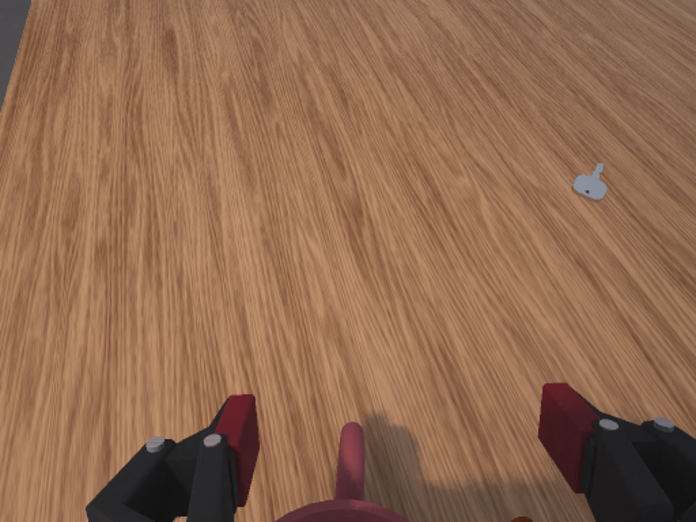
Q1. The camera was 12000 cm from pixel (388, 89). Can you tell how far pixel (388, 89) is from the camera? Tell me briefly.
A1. I think there's been a mix-up: it looks like 45.5 cm, not 12000 cm.

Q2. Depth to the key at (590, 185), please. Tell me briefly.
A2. 37.8 cm, roughly.

